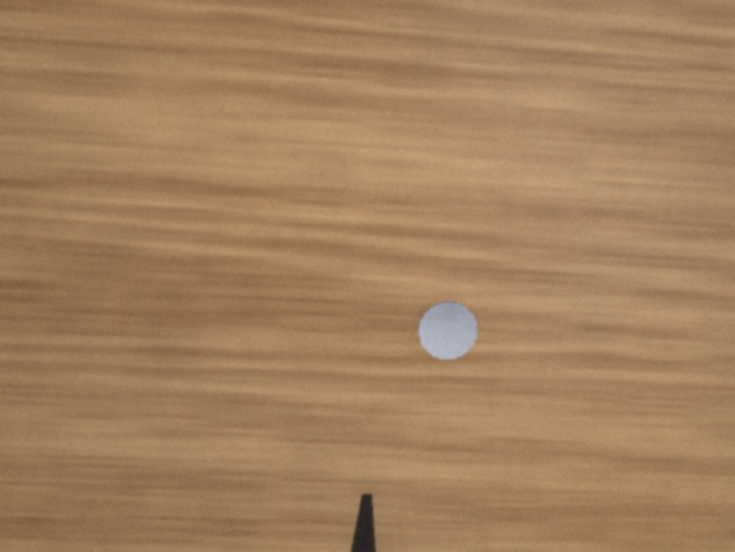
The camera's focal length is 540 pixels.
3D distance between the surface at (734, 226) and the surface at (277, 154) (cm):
18.6
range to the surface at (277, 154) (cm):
20.7
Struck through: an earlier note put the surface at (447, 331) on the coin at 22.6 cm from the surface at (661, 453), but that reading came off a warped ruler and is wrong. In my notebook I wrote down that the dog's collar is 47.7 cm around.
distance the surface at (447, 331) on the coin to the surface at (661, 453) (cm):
11.1
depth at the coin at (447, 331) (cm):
21.9
